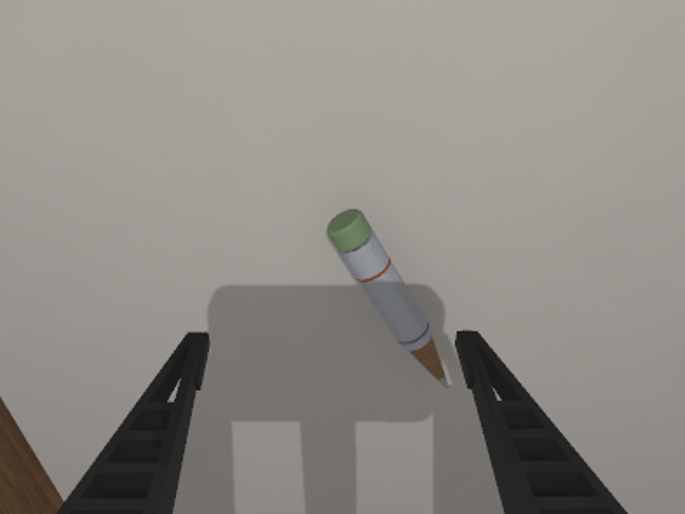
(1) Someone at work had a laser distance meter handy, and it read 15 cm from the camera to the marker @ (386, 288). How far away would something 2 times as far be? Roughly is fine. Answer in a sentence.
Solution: That would be 30 cm.
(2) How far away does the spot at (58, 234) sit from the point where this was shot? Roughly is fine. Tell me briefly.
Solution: 15 cm.
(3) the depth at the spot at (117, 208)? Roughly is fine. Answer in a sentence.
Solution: It's 15 cm away.
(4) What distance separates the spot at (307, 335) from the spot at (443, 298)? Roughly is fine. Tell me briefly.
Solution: Straight line: 4 cm.
